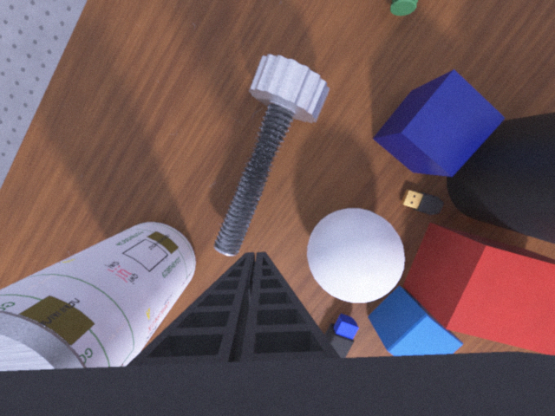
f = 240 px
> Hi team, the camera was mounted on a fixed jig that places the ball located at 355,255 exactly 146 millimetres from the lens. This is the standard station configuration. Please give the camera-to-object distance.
146 millimetres.
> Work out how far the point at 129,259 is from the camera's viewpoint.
Roughly 142 millimetres.
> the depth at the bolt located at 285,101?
Roughly 148 millimetres.
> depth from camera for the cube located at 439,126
Roughly 149 millimetres.
